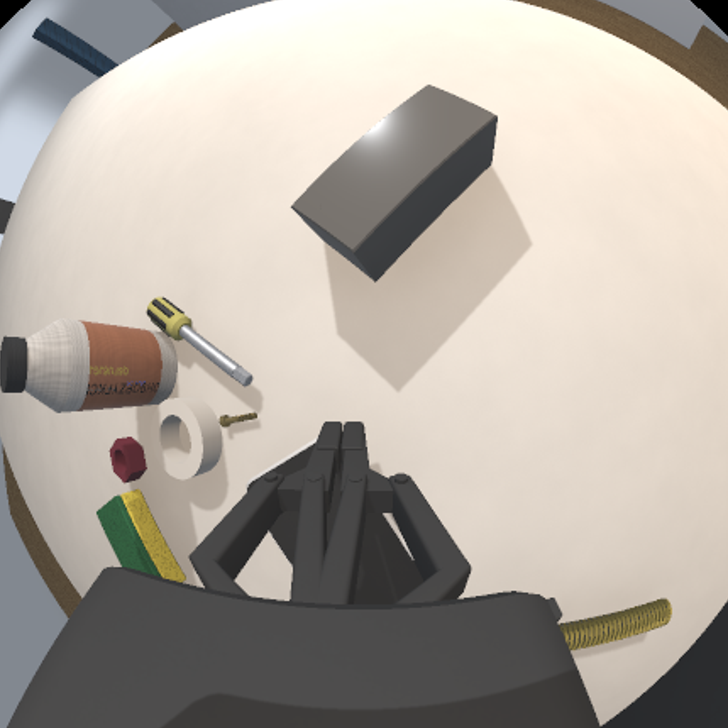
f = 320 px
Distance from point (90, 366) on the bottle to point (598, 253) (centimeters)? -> about 28.4 cm
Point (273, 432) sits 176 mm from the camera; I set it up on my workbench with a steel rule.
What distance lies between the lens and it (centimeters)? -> 17.6 cm
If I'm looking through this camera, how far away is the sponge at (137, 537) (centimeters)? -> about 17.8 cm
